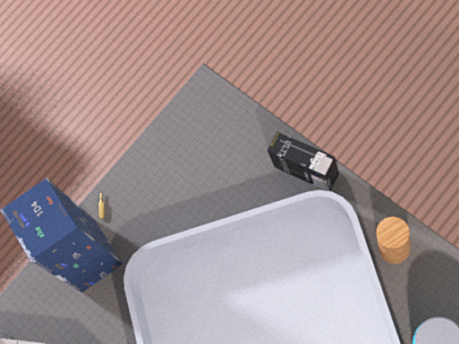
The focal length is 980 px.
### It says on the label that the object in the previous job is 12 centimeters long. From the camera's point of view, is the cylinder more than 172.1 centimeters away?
No

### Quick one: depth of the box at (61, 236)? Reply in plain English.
Estimated at 115.6 centimeters.

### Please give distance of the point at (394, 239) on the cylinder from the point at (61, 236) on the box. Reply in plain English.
Approximately 40.3 centimeters.

